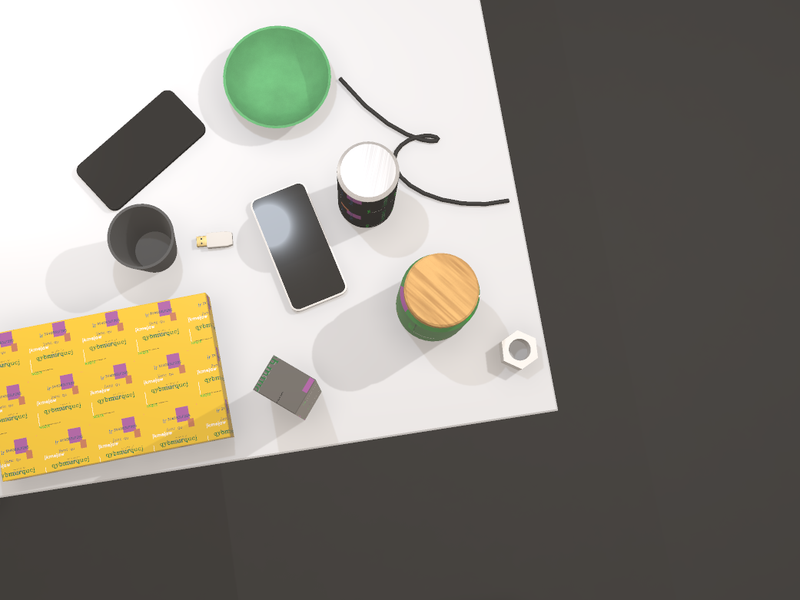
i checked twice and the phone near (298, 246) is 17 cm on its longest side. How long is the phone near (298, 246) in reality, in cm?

17

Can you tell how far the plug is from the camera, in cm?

125.3

